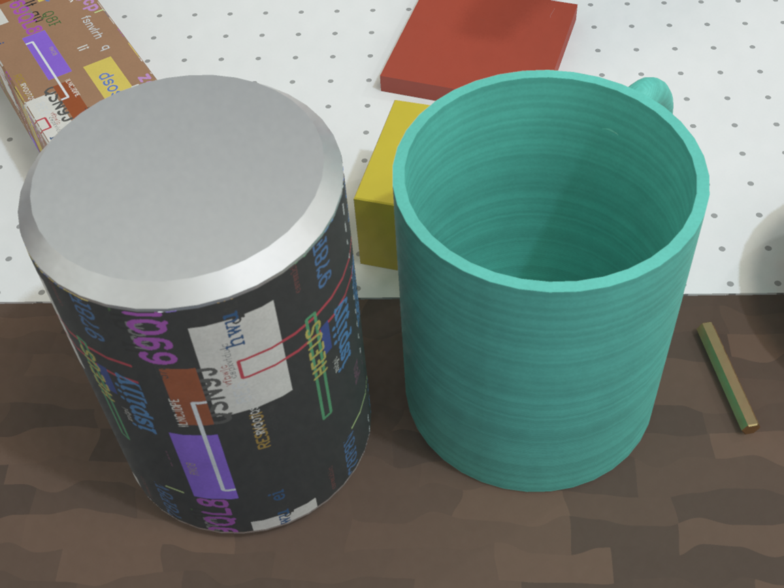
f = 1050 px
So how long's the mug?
Roughly 4.6 inches at its longest.
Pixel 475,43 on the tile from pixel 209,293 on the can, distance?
That's roughly 9.4 inches.
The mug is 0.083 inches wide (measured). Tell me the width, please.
0.083 inches can't be right. It looks like about 2.8 inches.
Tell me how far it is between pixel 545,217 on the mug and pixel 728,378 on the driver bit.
I get 2.9 inches.
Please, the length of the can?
Probably 4.9 inches.
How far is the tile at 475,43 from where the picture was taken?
That's 16.6 inches.
